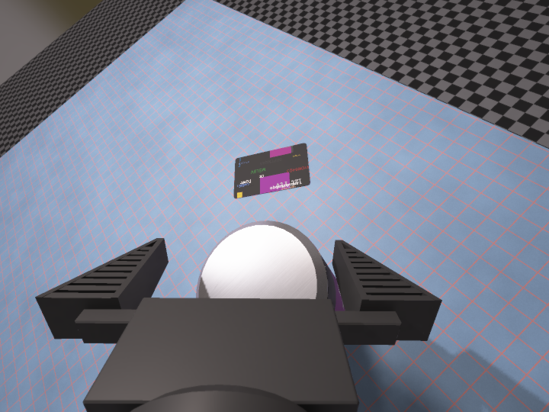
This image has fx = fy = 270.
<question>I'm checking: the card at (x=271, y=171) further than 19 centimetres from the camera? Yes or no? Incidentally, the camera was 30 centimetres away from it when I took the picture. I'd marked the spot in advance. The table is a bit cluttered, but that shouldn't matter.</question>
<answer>Yes</answer>
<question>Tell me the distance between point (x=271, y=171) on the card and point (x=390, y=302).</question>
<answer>It comes to 22.1 centimetres.</answer>
